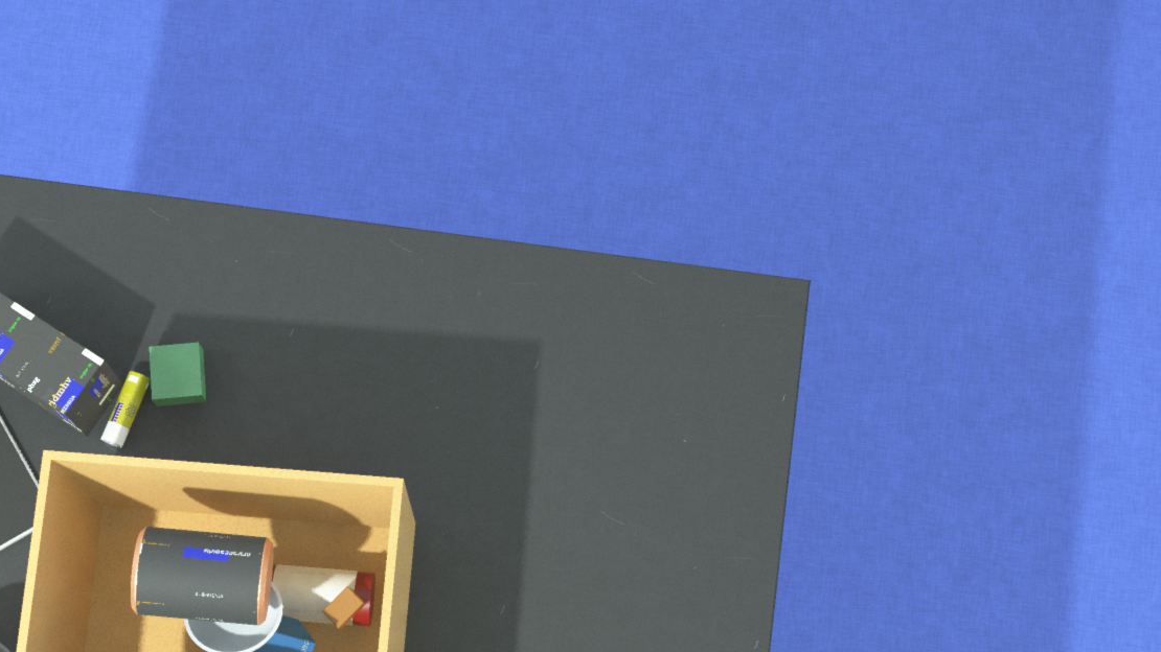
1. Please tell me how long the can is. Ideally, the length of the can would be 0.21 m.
0.11 m
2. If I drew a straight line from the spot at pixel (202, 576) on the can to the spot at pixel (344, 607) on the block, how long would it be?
0.18 m
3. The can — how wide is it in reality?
0.07 m
